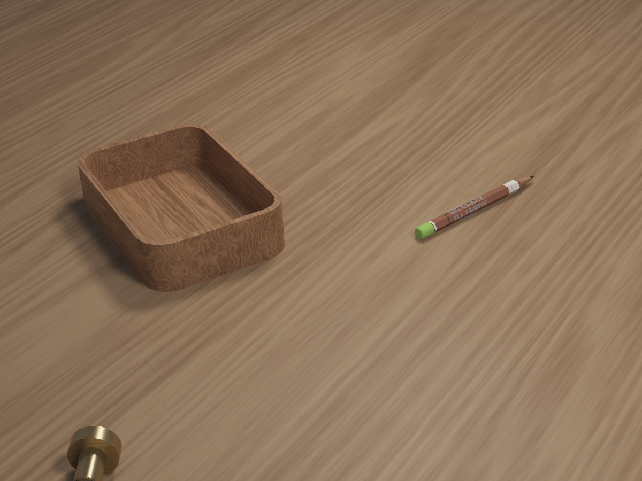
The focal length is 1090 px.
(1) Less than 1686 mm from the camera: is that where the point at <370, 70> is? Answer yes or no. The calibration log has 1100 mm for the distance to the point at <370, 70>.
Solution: Yes.
